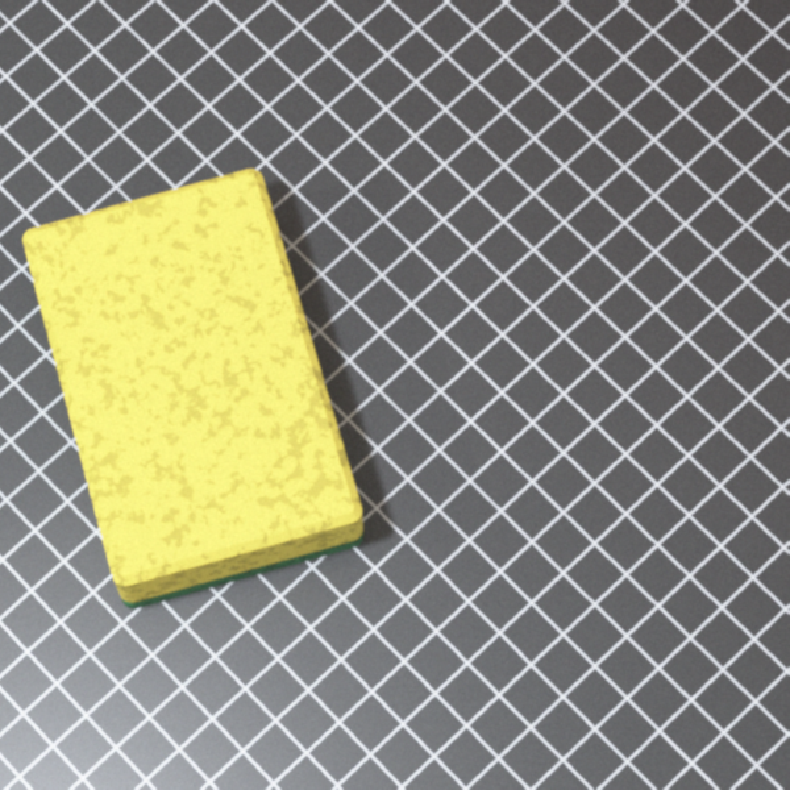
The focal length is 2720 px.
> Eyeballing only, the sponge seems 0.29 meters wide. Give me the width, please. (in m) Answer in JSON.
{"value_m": 0.06}
